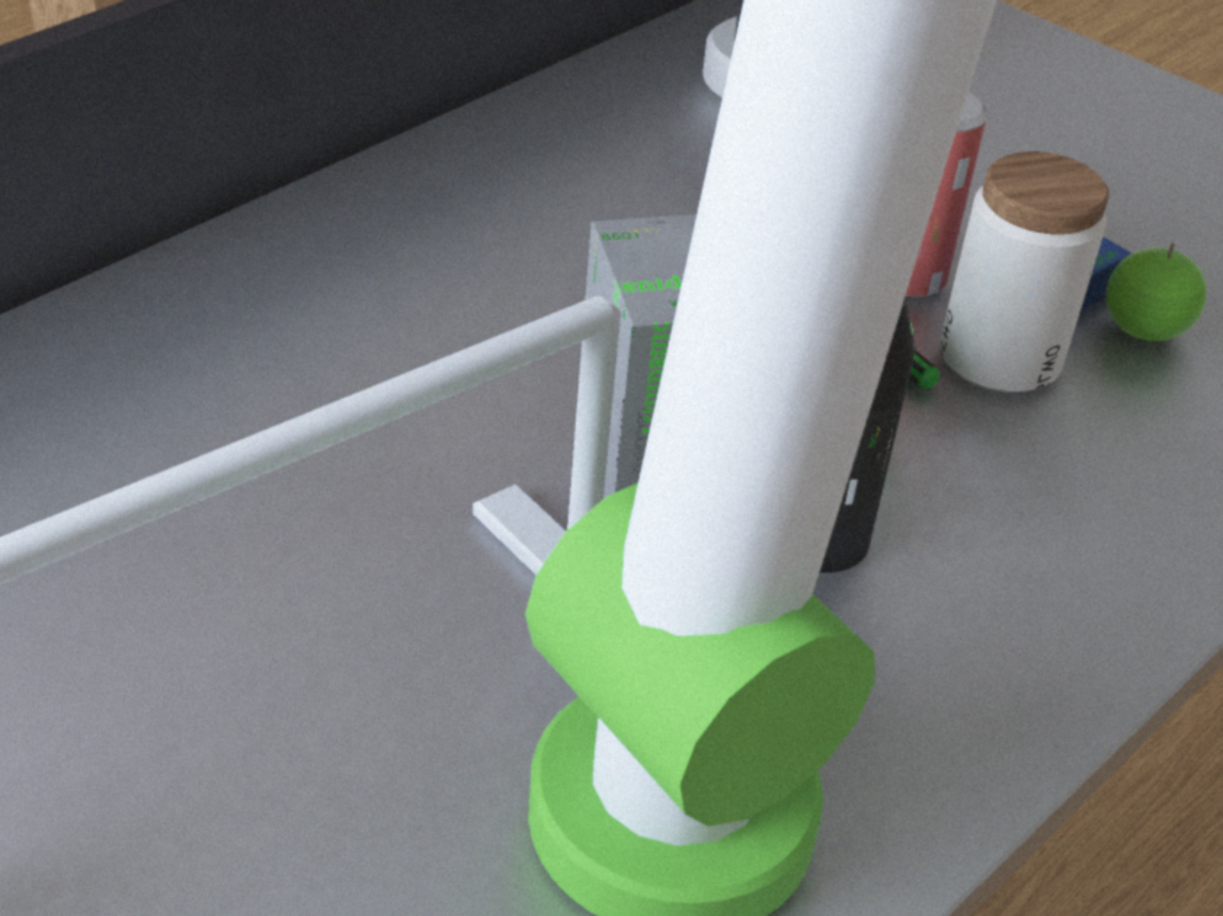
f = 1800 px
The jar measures 0.076 m across.
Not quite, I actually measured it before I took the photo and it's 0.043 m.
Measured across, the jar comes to 0.043 m.
